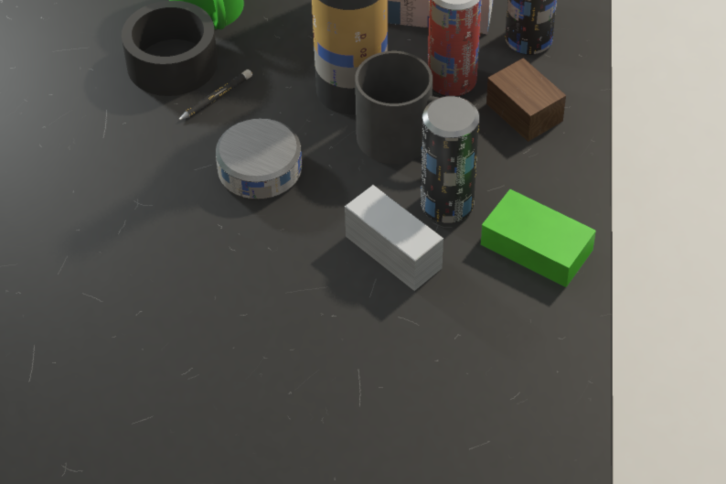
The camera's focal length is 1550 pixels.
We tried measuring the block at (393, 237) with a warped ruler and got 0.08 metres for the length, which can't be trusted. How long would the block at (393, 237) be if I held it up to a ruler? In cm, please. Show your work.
Distance from the camera ≈ 148.1 cm
Opposite edges: (350, 202), (437, 271)
Apparent span = √((437 − 350)² + (271 − 202)²) = 111 px
True span = distance from the camera × apparent span ÷ focal length = 148.1 × 111 ÷ 1550 = 10.6 cm
